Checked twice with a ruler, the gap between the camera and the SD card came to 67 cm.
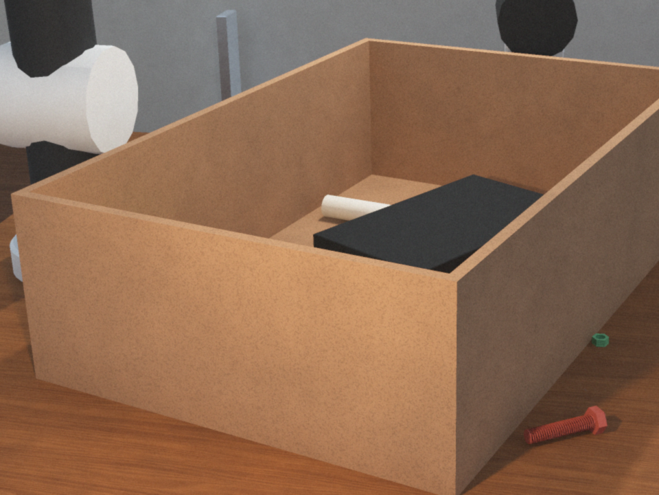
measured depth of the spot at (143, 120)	473 cm
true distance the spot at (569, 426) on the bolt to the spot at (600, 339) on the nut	16 cm
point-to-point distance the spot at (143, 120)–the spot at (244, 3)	62 cm
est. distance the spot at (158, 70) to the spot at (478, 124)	332 cm
